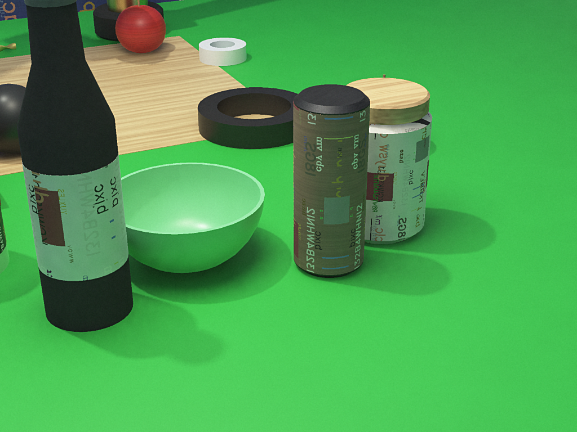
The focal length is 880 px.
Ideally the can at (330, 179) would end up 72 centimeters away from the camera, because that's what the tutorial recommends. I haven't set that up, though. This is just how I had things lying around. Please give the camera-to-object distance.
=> Roughly 61 centimeters.
